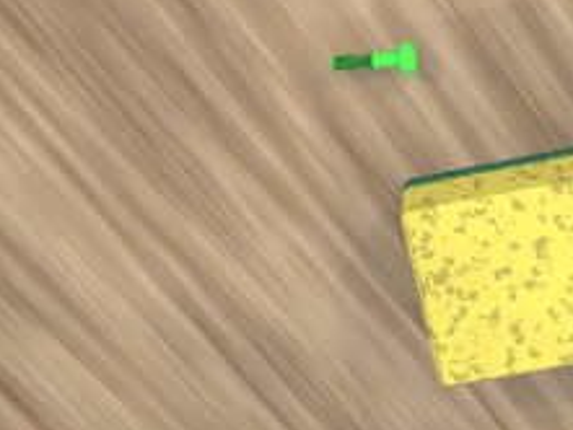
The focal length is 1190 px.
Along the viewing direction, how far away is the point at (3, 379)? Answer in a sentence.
It's 422mm away.
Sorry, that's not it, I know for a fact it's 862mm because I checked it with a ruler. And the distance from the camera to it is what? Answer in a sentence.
I'll go with the given 862mm.
